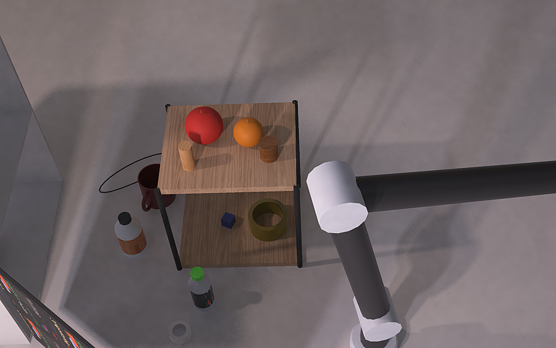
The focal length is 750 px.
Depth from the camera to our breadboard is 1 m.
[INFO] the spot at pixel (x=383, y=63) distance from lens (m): 2.2
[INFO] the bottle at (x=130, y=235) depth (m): 1.8
